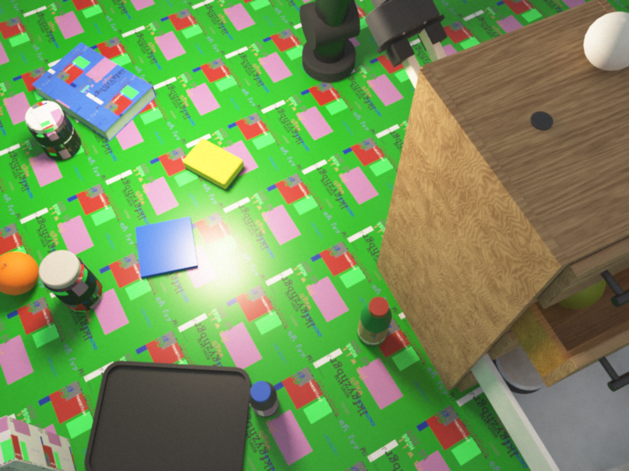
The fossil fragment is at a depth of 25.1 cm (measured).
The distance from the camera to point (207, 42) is 134.3 cm.
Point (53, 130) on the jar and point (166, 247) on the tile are 30.7 cm apart.
